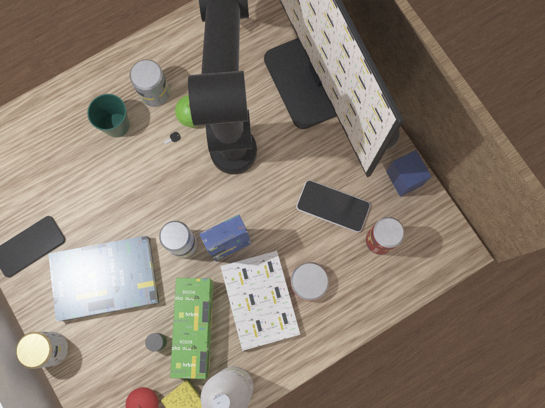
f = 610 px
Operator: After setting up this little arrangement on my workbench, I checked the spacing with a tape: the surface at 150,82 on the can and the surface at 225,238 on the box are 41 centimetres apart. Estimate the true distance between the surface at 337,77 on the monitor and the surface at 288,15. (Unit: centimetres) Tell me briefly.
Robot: I get 27 centimetres.
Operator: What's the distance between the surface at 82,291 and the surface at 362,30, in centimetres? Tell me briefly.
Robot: It comes to 85 centimetres.
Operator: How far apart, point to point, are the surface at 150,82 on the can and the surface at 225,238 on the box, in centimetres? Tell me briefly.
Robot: It's 41 centimetres.
